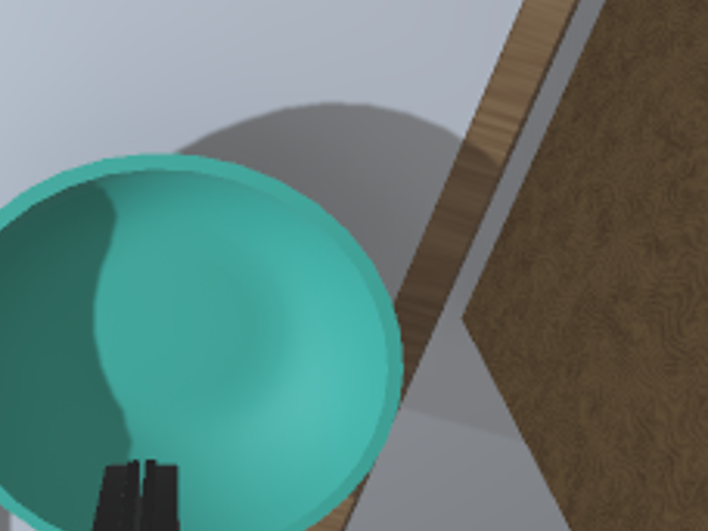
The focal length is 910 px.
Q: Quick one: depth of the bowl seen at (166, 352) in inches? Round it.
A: About 8 in
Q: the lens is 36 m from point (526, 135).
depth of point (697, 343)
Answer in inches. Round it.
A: About 24 in
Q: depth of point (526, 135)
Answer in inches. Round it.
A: 36 m can't be right. It looks like about 36 in.
